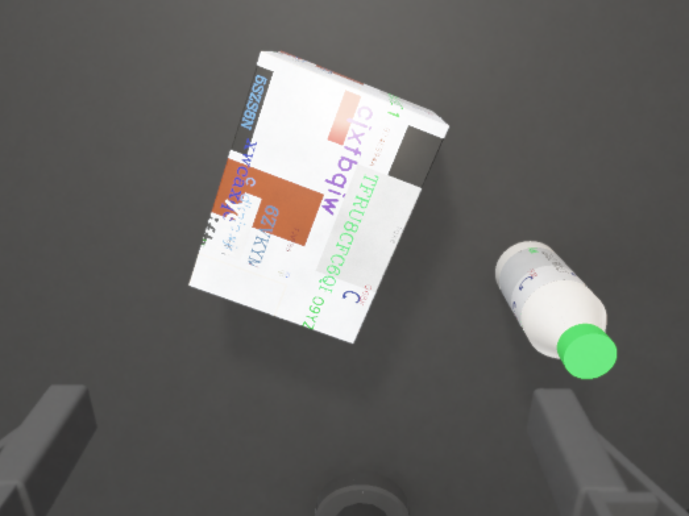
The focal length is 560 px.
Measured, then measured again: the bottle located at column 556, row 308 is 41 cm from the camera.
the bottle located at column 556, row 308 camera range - 41 cm.
